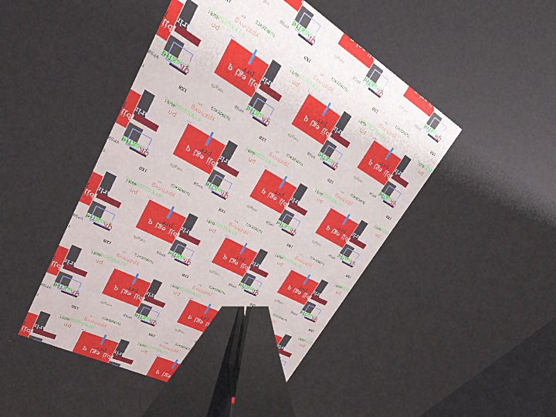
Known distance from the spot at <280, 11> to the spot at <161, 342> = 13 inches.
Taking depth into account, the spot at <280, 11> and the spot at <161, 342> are 13 inches apart.
